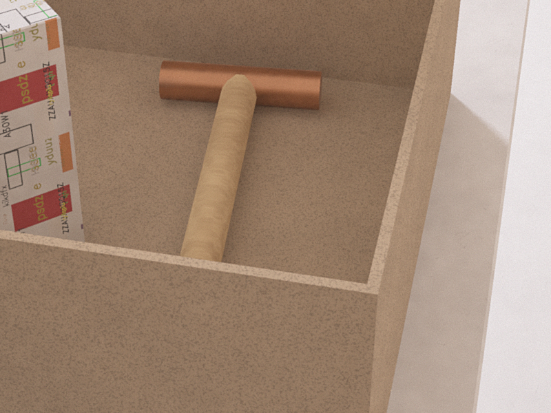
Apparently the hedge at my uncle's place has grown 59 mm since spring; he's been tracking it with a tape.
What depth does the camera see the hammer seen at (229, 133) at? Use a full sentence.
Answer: Along the camera's viewing axis, the hammer seen at (229, 133) is 882 mm out.
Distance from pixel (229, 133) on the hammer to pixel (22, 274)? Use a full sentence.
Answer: The segment joining pixel (229, 133) on the hammer and pixel (22, 274) has a length of 307 mm.
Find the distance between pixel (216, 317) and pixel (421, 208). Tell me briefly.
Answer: As the crow flies, pixel (216, 317) to pixel (421, 208) is 246 mm.
